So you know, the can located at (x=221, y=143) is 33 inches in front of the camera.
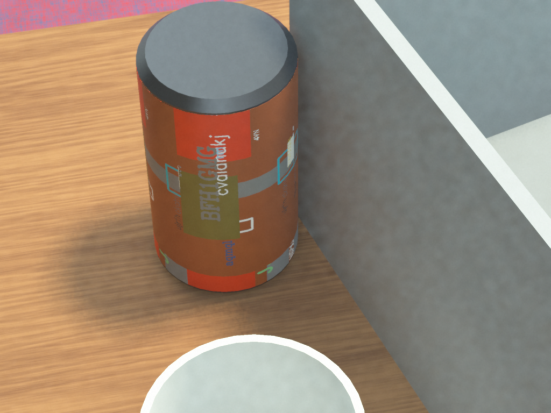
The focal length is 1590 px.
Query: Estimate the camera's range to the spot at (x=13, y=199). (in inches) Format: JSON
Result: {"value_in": 39}
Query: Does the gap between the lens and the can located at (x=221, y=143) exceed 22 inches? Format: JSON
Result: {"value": true}
